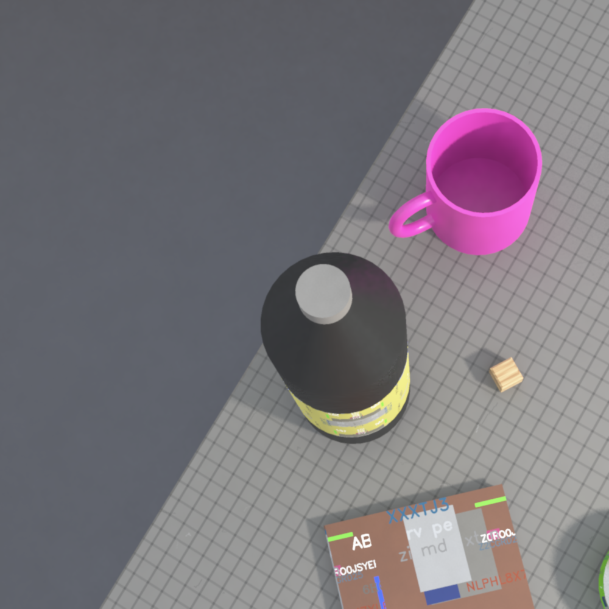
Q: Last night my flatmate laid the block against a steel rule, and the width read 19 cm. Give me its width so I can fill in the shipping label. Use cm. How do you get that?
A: 19 cm can't be right, so I'll go by the picture.
Depth ≈ 96.9 cm
Endpoints: (494, 381), (517, 368)
Size in pixels = sqrt((517 - 494)^2 + (381 - 368)^2) = 26 px
Focal length ≈ 1280 px
Physical size = depth * size in pixels / focal length = 96.9 * 26 / 1280 = 2.0 cm
